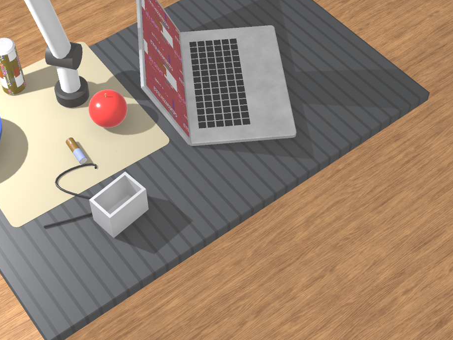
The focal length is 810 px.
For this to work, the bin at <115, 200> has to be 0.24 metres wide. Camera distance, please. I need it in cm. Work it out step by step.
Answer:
Actual span ≈ 11.3 cm
Opposite edges: (96, 222), (141, 185)
Apparent span = sqrt((141 - 96)^2 + (222 - 185)^2) = 58 px
Distance = focal length * actual span / apparent span = 810 * 11.3 / 58 = 157.8 cm
